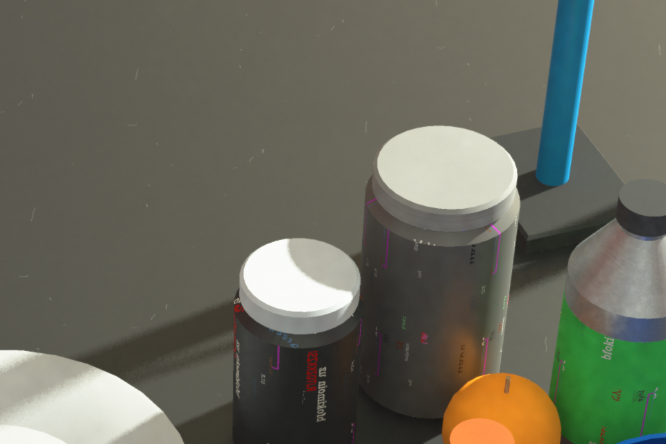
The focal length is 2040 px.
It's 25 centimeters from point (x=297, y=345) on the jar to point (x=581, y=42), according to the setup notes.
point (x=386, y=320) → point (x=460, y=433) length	11.6 centimeters
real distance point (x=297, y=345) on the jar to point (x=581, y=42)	25 centimeters
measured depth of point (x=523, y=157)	108.4 centimeters
